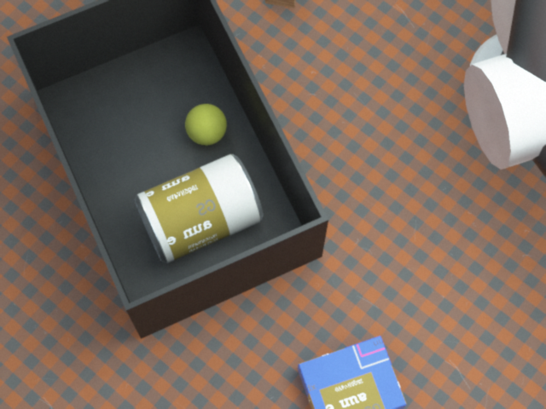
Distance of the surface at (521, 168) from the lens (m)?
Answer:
roughly 1.125 metres
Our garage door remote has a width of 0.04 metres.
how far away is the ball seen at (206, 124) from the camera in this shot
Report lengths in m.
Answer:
roughly 1.091 metres
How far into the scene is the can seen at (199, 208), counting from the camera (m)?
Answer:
roughly 1.028 metres
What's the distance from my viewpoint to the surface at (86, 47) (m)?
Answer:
roughly 1.112 metres
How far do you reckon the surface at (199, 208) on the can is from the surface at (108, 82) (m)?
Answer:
roughly 0.211 metres
